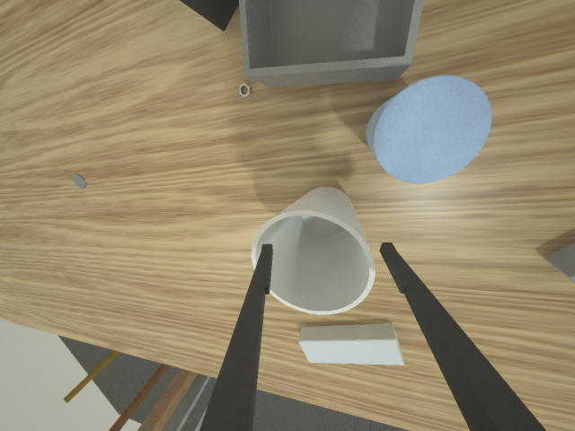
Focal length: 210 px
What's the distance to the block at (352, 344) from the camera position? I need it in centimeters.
approx. 23.7 cm

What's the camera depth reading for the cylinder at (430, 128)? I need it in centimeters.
approx. 9.3 cm

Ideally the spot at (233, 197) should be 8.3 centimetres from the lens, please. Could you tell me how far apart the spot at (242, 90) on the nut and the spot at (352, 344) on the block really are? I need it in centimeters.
approx. 28.8 cm

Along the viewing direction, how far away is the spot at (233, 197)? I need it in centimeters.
approx. 23.1 cm

